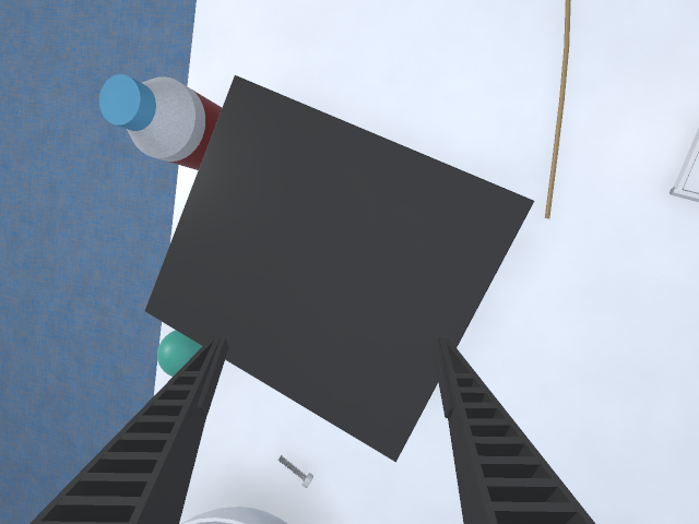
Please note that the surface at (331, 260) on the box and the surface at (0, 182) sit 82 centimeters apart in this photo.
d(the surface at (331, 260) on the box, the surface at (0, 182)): 82 centimeters
